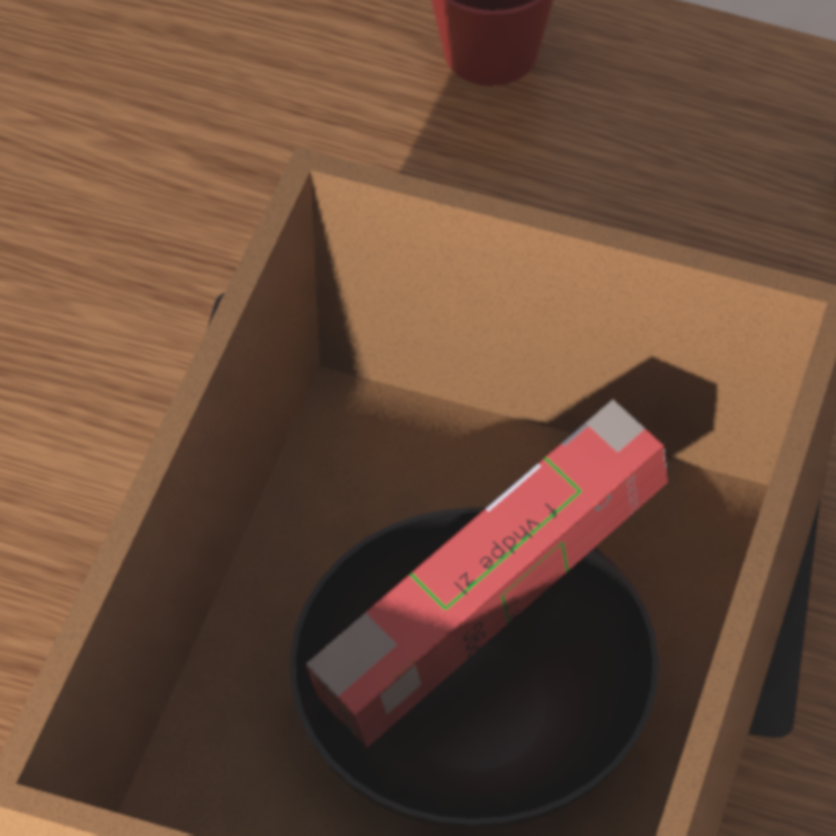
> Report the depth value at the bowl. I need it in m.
1.57 meters.
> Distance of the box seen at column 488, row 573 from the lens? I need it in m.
1.52 meters.
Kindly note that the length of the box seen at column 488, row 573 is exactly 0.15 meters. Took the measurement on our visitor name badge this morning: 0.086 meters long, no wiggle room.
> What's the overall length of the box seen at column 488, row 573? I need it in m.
0.15 meters.
